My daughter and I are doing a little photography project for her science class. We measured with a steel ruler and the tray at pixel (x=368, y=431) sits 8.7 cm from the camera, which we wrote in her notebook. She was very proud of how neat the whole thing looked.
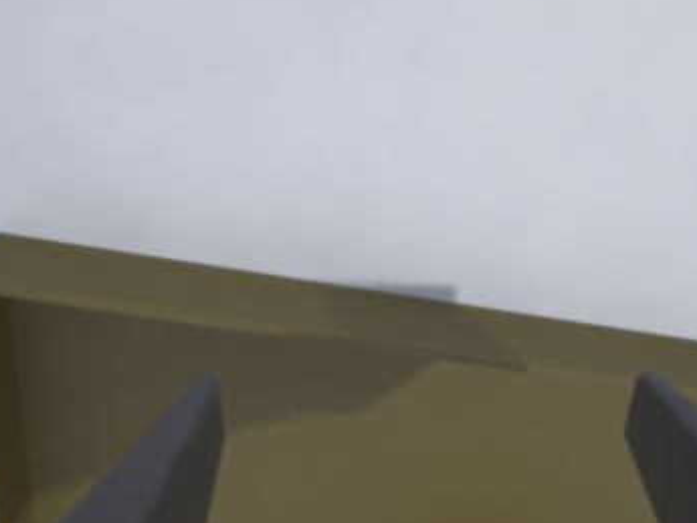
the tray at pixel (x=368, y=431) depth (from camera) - 8.7 cm
